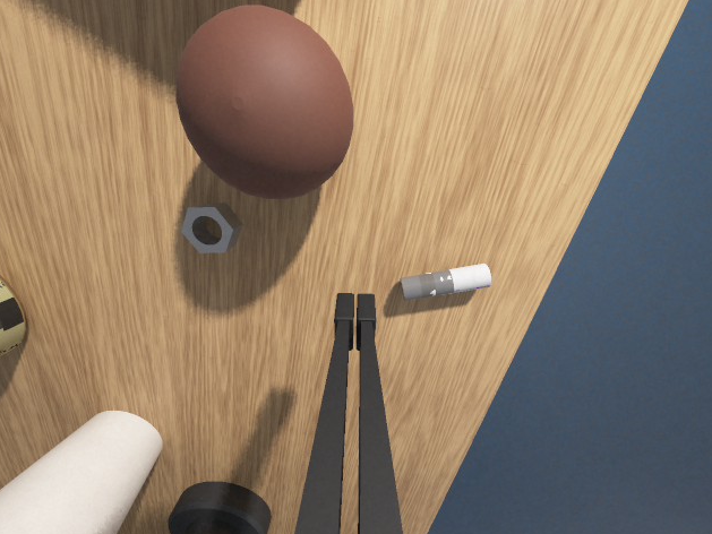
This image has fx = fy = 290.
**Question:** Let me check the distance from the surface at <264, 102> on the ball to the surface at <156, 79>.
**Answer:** 10.1 cm

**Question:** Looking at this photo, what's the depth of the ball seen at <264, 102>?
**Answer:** 8.8 cm

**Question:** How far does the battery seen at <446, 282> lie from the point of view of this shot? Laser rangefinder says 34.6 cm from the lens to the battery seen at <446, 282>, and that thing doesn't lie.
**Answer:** 34.6 cm

